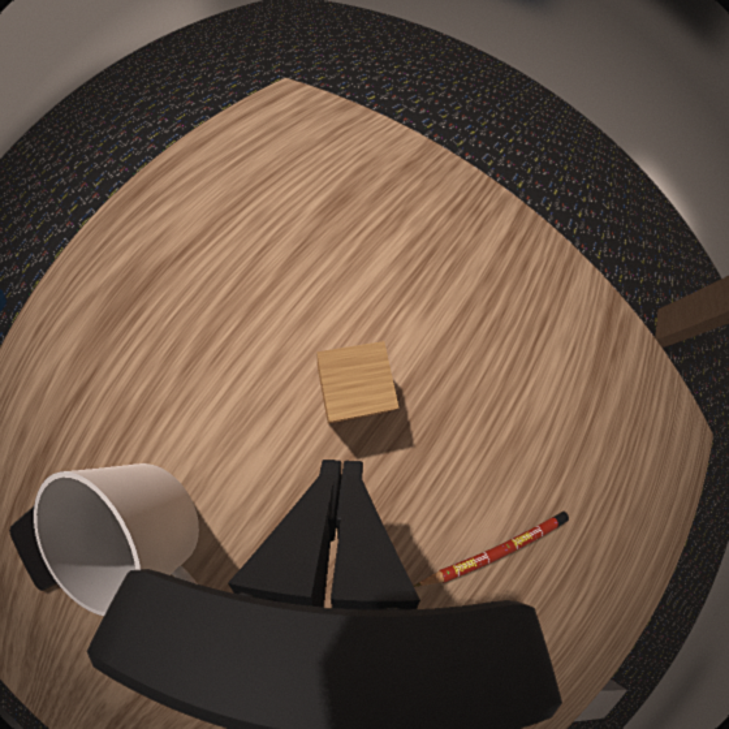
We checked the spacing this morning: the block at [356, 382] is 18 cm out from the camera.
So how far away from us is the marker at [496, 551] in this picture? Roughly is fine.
Approximately 20 cm.

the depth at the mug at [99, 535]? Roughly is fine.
Approximately 14 cm.

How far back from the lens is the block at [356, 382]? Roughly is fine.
18 cm.

